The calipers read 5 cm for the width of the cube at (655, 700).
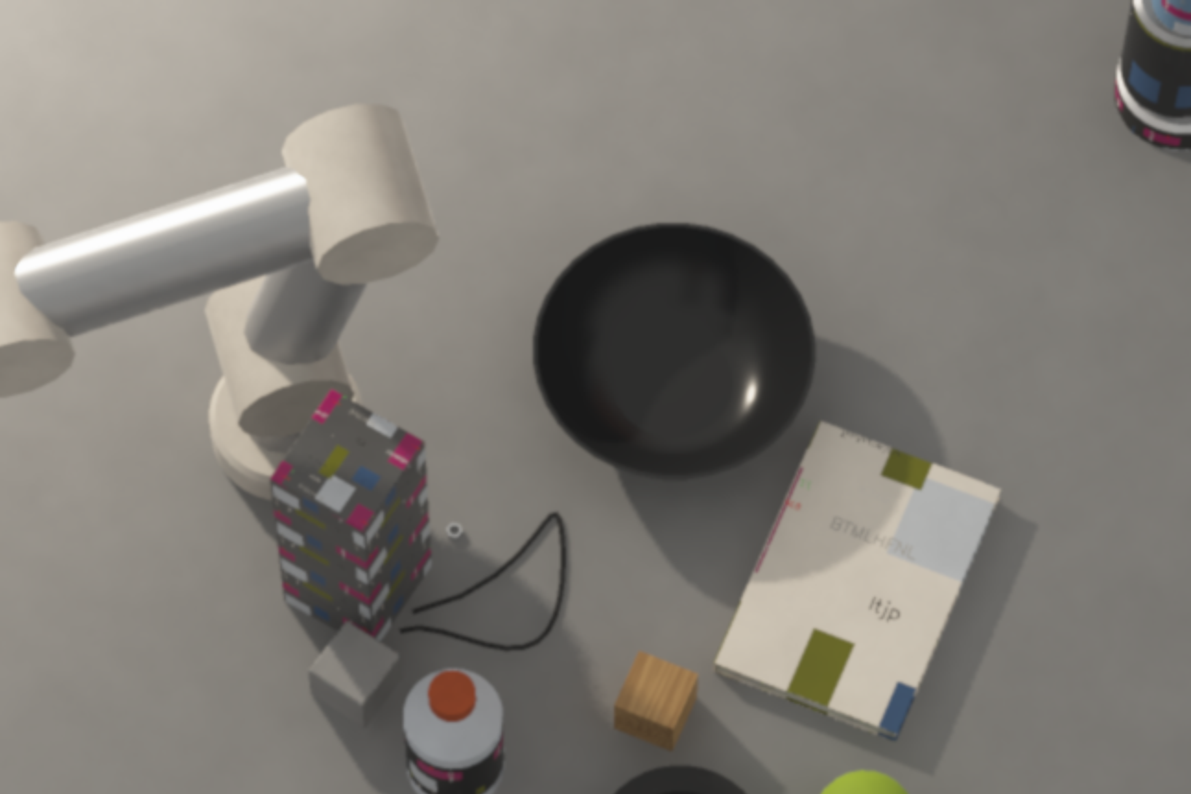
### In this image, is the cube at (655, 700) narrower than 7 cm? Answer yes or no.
Yes.

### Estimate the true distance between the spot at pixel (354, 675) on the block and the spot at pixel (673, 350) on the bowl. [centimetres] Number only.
35

